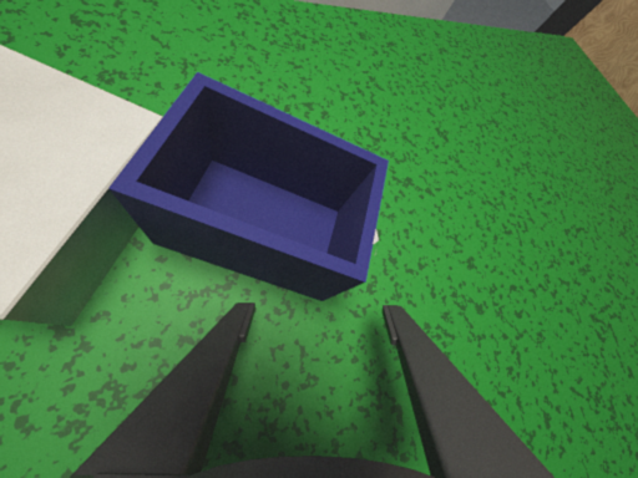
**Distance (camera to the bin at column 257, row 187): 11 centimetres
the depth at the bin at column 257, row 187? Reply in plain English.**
The answer is 11 centimetres.

